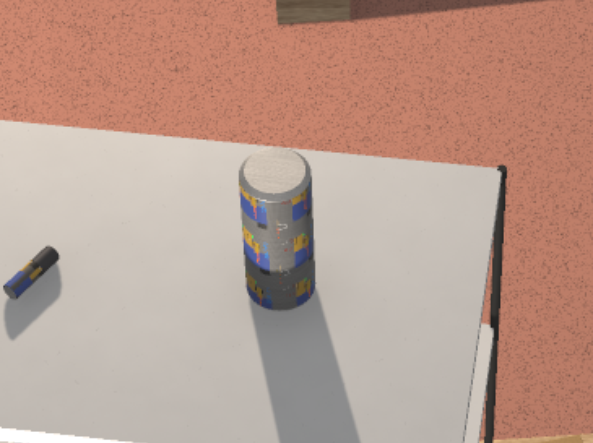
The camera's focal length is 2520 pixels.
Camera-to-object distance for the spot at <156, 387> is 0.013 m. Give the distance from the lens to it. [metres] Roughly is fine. It looks closer to 1.9 m, so I'd double-check that 0.013 m.
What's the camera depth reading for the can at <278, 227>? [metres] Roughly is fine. 1.8 m.
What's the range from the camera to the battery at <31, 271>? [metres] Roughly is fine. 1.9 m.
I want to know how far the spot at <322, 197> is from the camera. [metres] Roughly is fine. 2 m.
